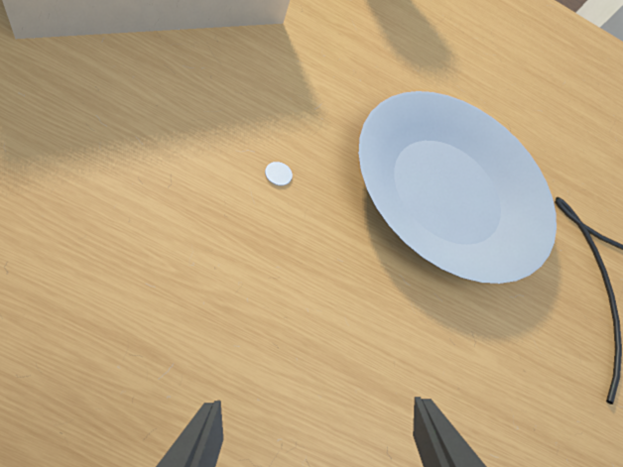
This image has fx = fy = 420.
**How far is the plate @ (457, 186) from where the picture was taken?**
353 millimetres

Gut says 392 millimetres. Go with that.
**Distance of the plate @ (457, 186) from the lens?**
353 millimetres

